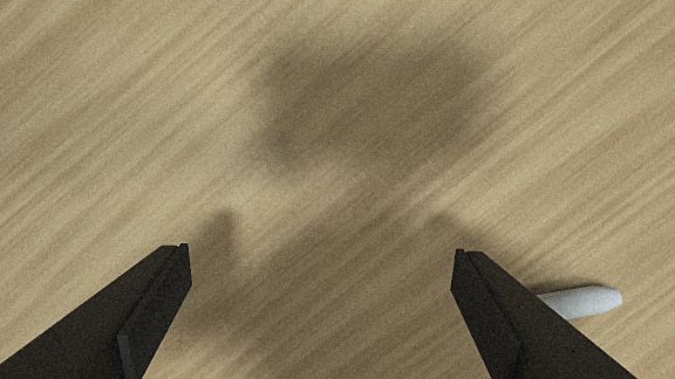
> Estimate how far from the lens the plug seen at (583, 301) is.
153 millimeters
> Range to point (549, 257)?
160 millimeters
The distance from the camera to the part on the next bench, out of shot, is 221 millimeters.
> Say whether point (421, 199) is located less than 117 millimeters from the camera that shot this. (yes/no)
no
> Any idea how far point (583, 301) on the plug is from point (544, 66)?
84 millimeters
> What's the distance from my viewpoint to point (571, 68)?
150 millimeters
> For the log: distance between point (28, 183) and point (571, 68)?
196 millimeters
